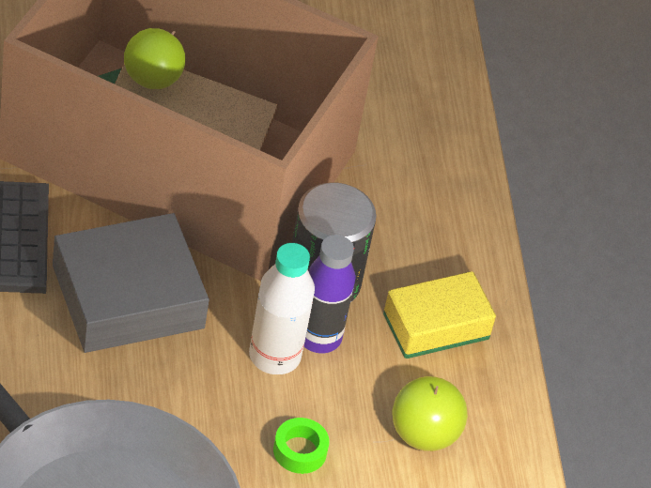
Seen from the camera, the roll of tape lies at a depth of 8.3 ft.
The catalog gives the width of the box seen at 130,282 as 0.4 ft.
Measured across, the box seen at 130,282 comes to 0.4 ft.
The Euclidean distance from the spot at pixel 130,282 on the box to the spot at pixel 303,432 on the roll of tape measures 0.7 ft.
